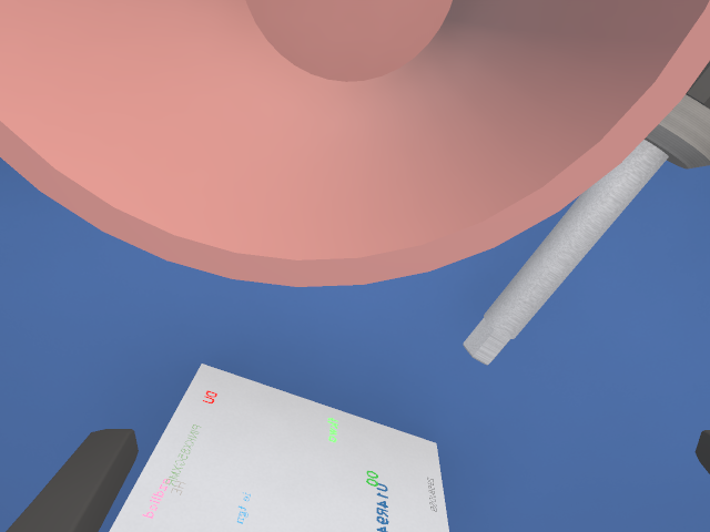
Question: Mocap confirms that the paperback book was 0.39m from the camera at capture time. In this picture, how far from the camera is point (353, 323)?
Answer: 0.157m

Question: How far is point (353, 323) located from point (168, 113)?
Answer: 0.096m

